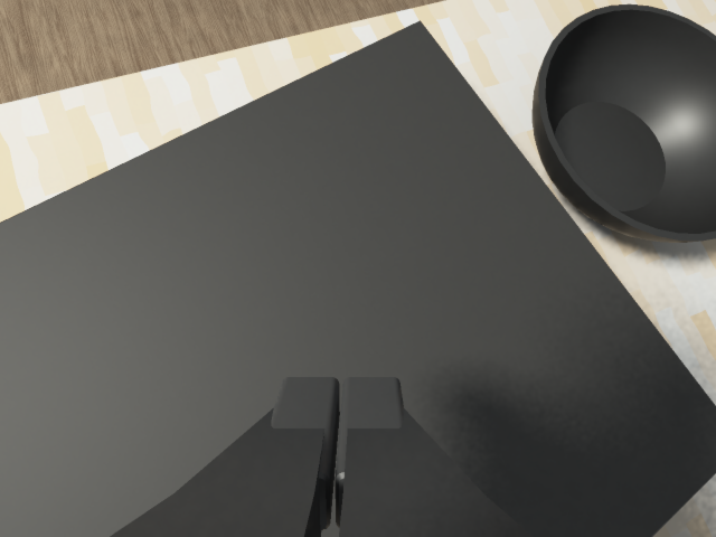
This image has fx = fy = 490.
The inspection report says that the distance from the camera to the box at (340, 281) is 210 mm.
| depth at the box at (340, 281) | 210 mm |
